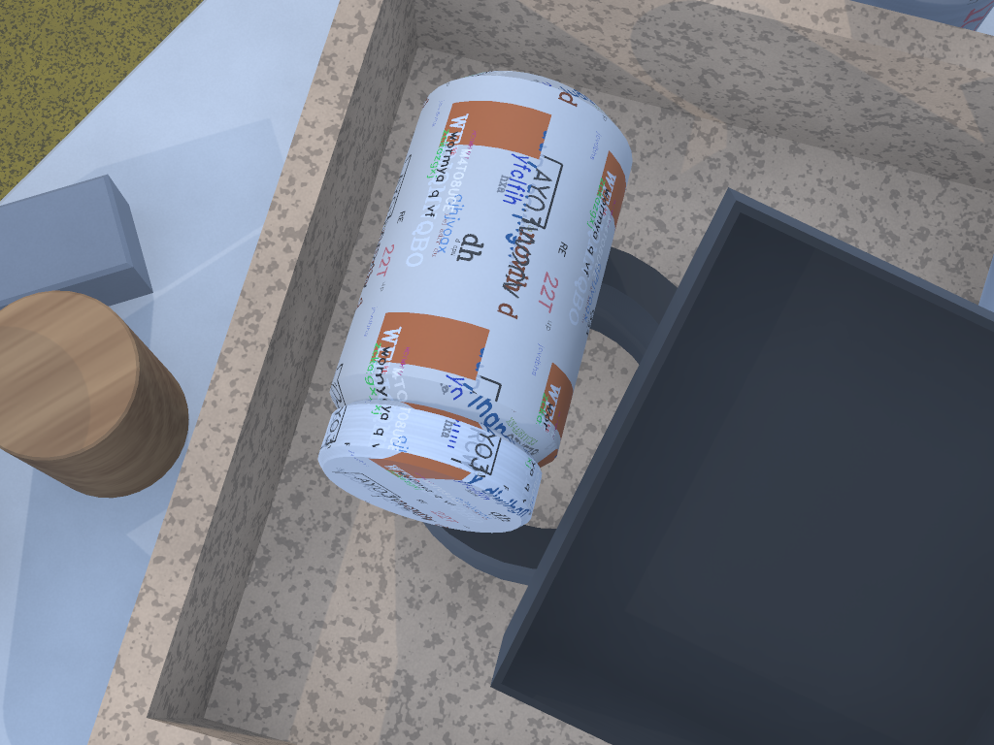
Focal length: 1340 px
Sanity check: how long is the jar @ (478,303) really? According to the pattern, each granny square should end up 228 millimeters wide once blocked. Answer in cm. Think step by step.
Depth ≈ 35.3 cm
Opposite edges: (418, 520), (533, 75)
Apparent size = √((533 − 418)² + (520 − 75)²) = 460 px
Physical size = depth × apparent size ÷ focal length = 35.3 × 460 ÷ 1340 = 12.1 cm
